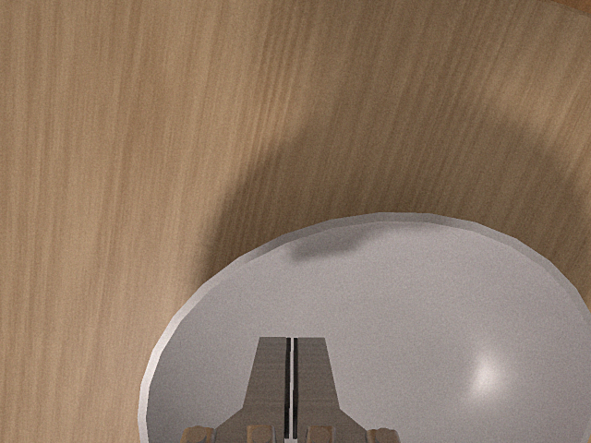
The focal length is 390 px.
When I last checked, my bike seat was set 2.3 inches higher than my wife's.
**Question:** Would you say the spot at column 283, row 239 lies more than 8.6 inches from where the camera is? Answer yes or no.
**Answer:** No.

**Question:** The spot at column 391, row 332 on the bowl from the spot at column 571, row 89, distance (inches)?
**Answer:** Approx. 4.8 inches.

